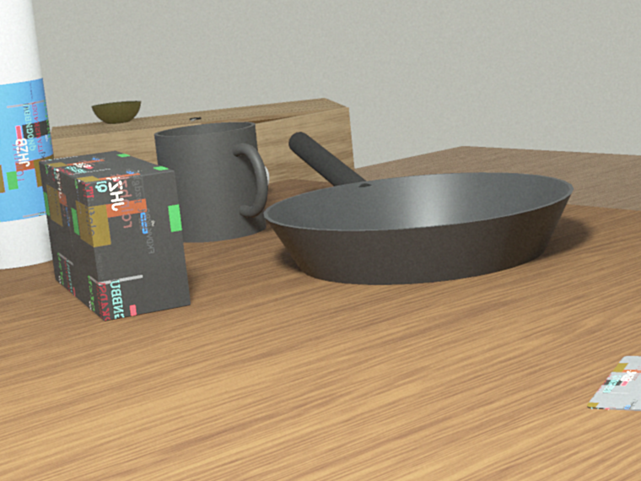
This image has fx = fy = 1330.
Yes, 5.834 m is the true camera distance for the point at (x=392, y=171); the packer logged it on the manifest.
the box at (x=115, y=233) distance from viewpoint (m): 0.798
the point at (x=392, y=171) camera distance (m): 5.834
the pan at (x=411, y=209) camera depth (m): 0.983
